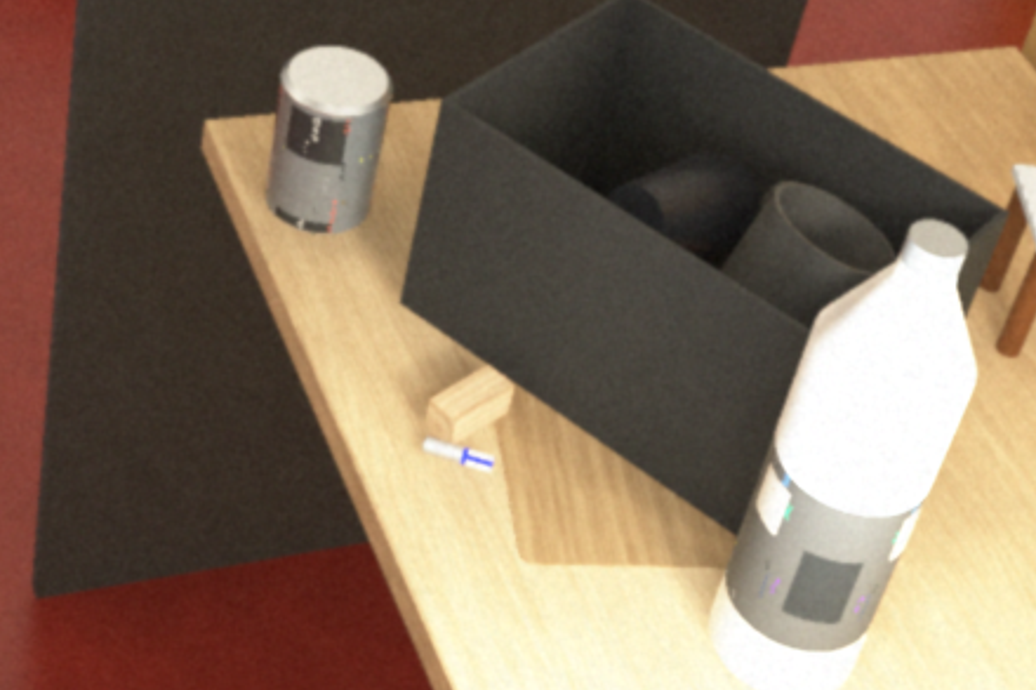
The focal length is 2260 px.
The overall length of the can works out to 12.5 cm.
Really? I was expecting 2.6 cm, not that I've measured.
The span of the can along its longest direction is 12.5 cm.
